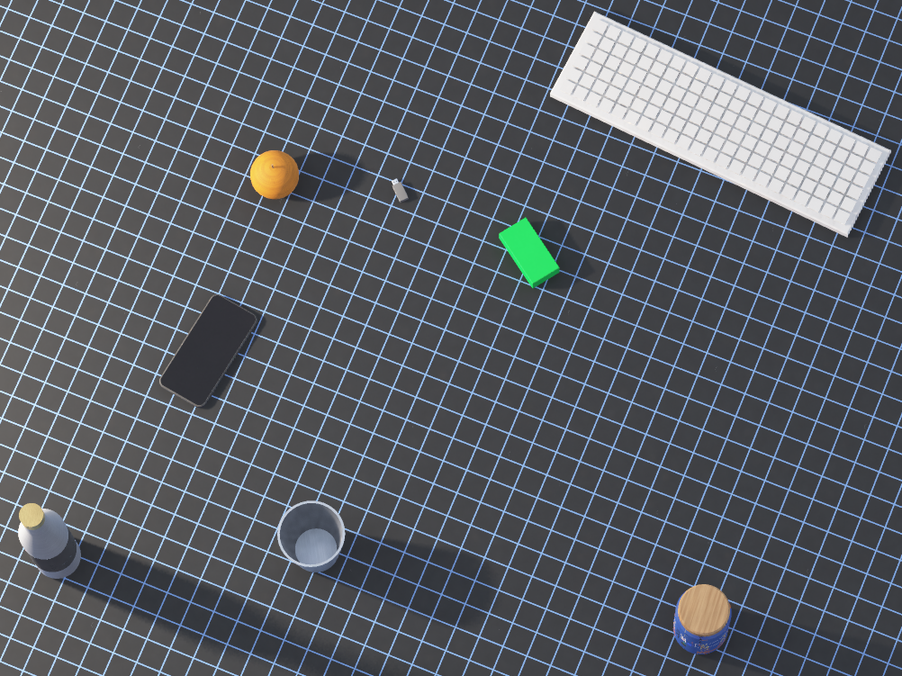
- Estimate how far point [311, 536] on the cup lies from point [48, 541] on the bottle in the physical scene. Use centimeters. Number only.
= 36
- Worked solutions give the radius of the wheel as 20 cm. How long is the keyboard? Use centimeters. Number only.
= 43
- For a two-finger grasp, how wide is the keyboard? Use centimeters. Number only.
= 13
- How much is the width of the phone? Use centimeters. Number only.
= 7
